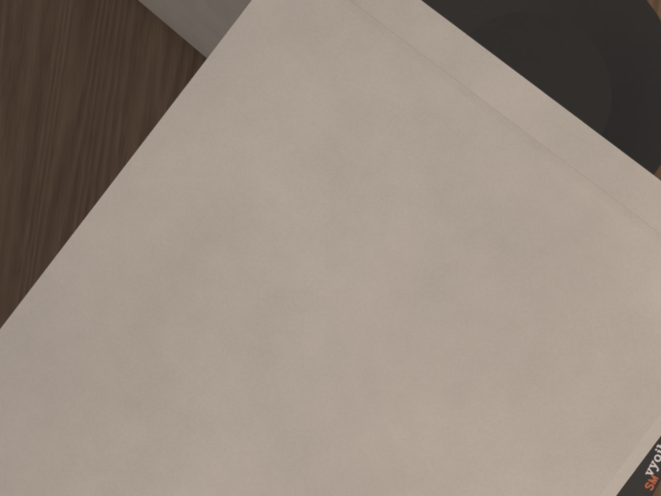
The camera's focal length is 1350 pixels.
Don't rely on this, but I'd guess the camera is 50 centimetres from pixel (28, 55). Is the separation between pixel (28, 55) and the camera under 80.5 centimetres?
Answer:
No.
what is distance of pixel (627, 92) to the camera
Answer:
Approx. 103.6 centimetres.
